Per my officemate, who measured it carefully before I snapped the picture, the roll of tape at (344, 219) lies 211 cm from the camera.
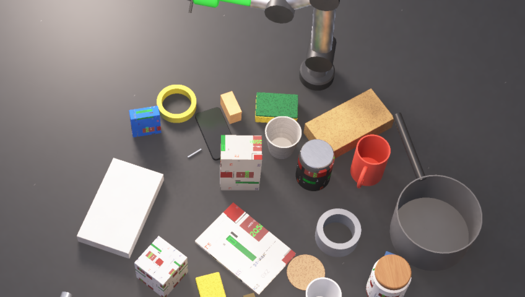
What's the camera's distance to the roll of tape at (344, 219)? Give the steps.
Distance from the camera: about 211.0 cm (as stated)
Answer: 211.0 cm
